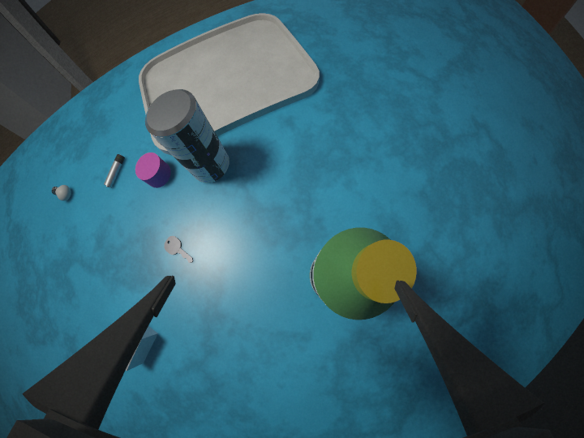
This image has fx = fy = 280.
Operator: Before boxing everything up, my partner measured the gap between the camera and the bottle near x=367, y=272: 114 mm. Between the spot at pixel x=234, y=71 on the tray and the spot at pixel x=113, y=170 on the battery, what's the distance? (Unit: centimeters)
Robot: Roughly 21.9 centimetres.
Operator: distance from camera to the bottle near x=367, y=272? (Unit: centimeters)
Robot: 11.4 centimetres.
